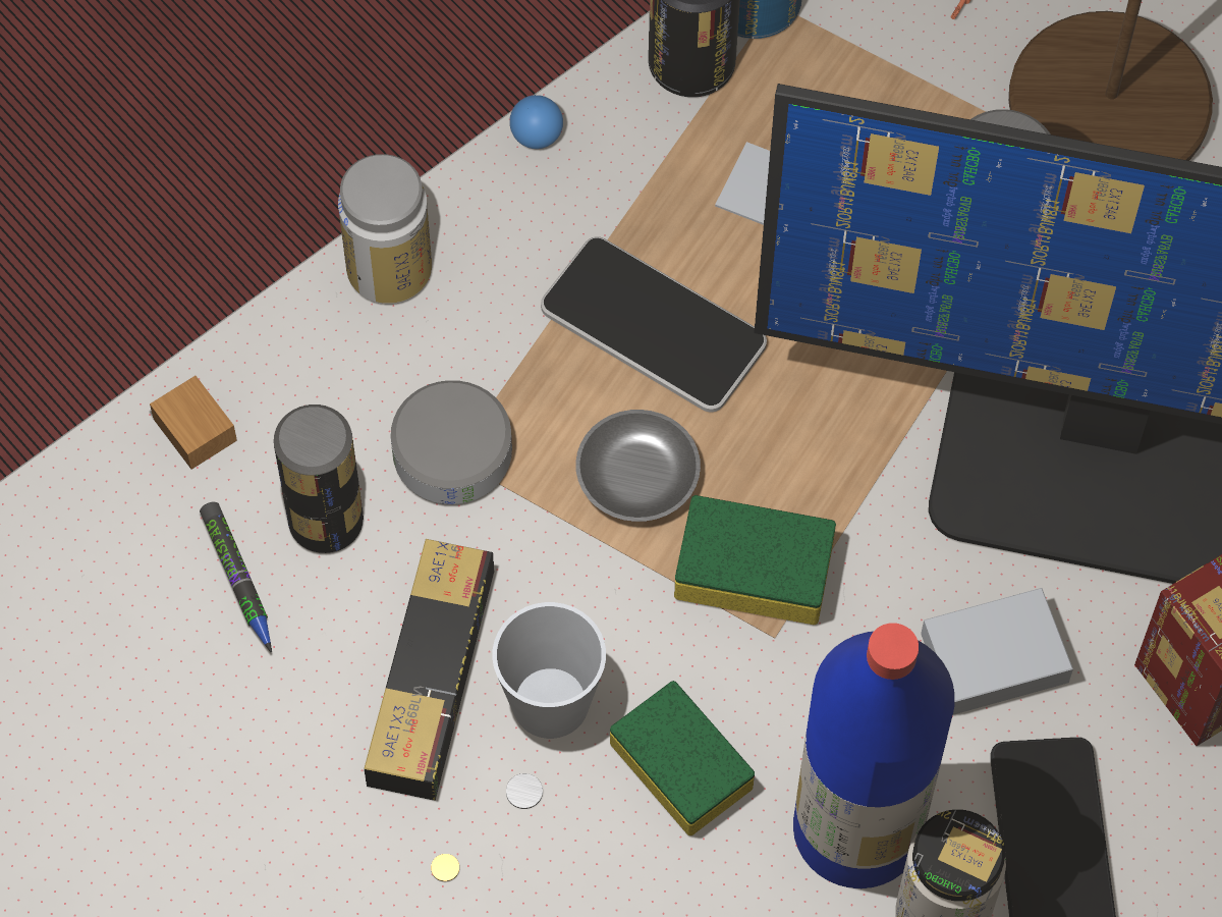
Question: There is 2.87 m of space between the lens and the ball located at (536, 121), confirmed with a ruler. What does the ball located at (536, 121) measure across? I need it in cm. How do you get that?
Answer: Depth = 287.0 cm, as given
Endpoints: (517, 140), (555, 103)
Size in the image = √((555 - 517)² + (140 - 103)²) = 53 px
Focal length ≈ 3490 px
Actual size = depth · size in the image / focal length = 287.0 · 53 / 3490 = 4.4 cm
